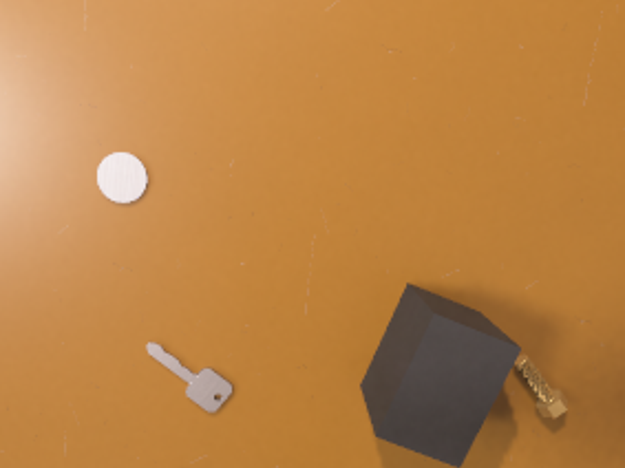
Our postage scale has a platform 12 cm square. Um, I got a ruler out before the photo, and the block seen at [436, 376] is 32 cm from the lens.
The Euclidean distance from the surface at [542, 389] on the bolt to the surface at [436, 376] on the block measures 11 cm.
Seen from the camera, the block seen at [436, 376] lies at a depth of 32 cm.
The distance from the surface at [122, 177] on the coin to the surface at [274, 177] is 9.5 cm.
